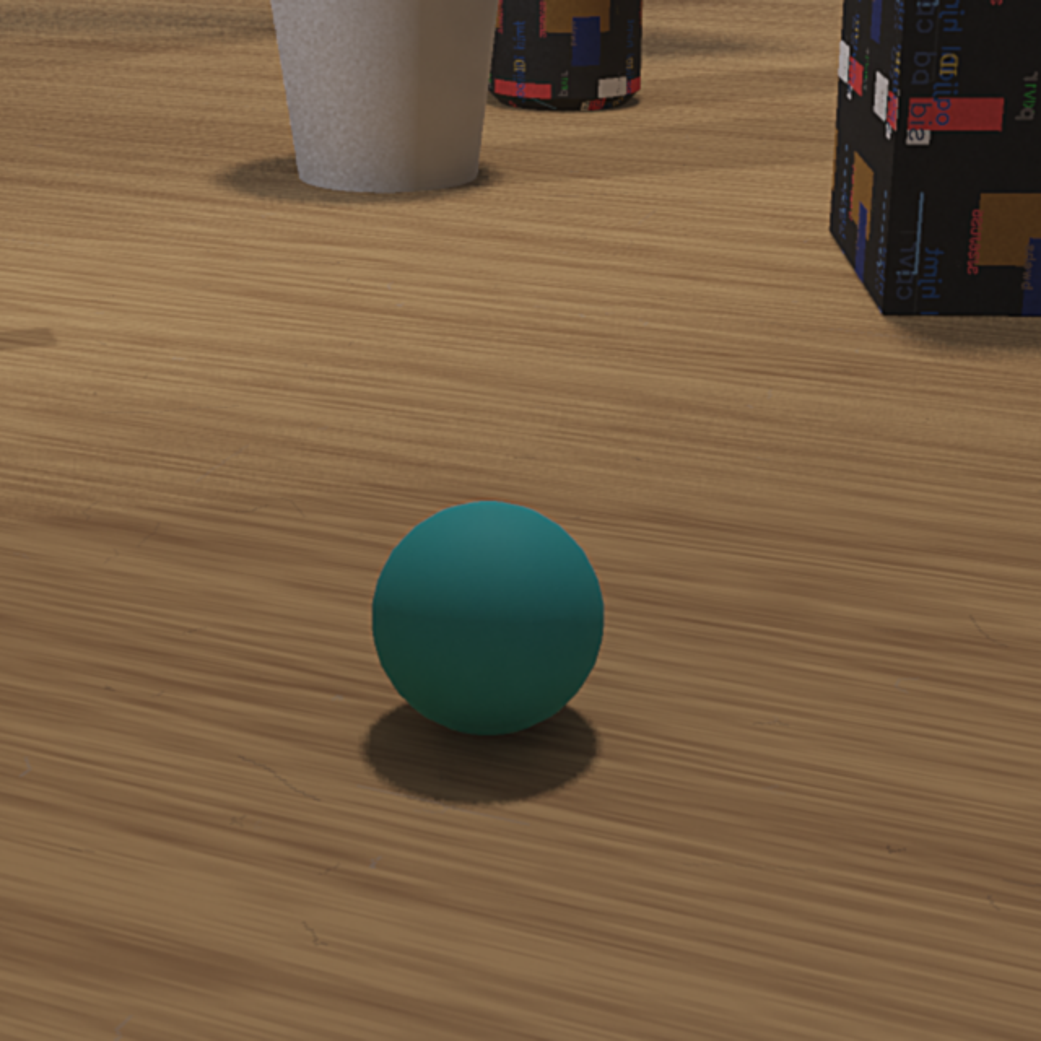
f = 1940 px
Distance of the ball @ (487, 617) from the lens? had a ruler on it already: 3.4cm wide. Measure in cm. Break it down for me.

Real size ≈ 3.4 cm (given)
Endpoints: (405, 700), (570, 535)
Apparent size = √((570 − 405)² + (700 − 535)²) = 233 px
Distance from the camera = focal length × real size / apparent size = 1940 × 3.4 / 233 = 28.3 cm
